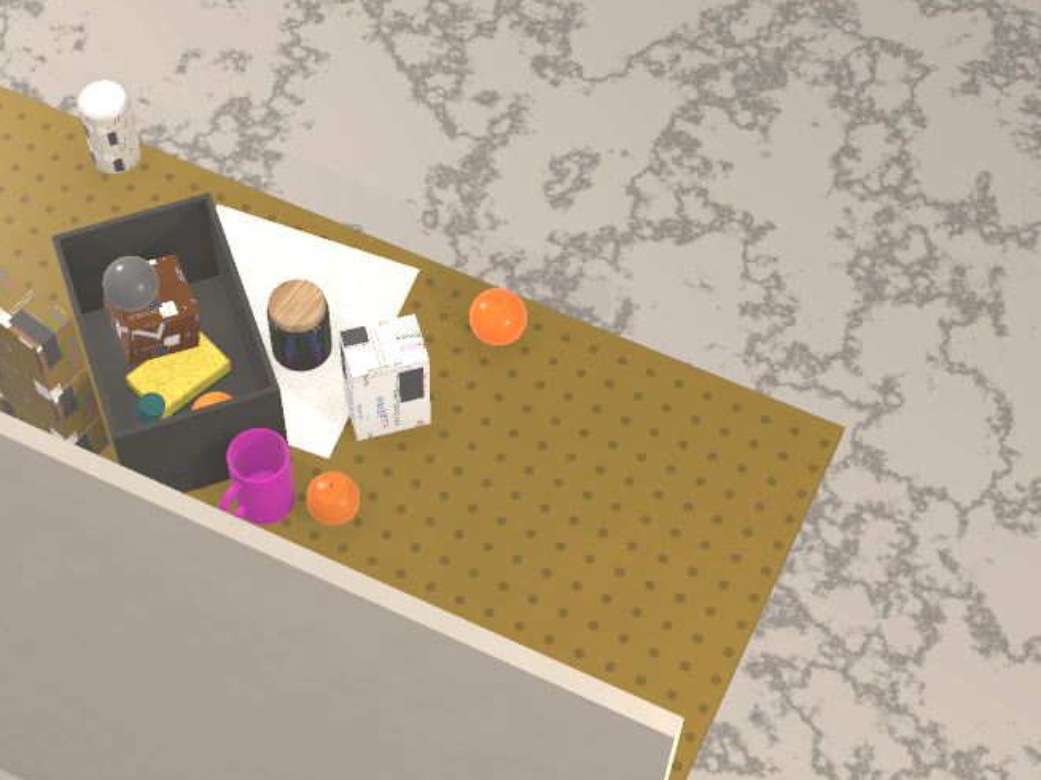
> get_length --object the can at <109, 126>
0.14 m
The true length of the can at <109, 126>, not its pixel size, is 0.14 m.
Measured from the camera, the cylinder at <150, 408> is 2.74 m away.
